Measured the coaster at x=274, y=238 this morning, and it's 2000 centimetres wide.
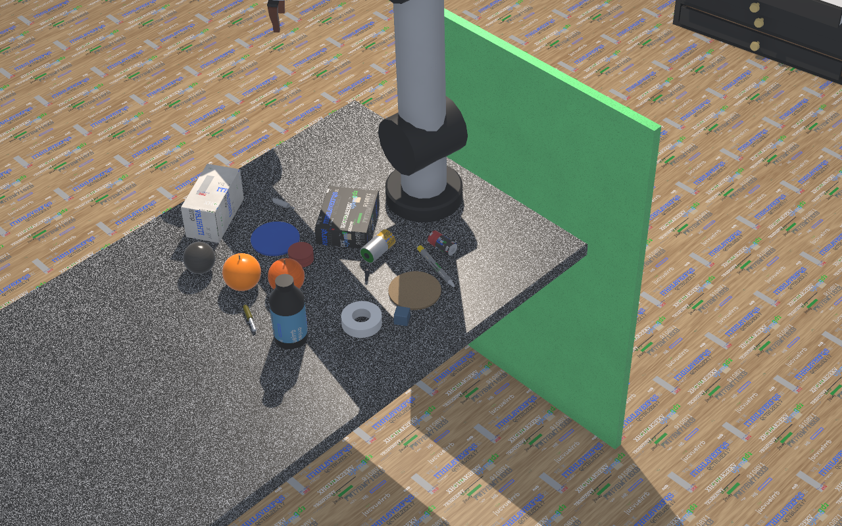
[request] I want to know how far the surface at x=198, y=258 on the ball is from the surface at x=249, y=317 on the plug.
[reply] 15 centimetres
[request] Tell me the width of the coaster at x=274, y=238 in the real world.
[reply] It looks closer to 9 centimetres, so I'd double-check that 2000 centimetres.
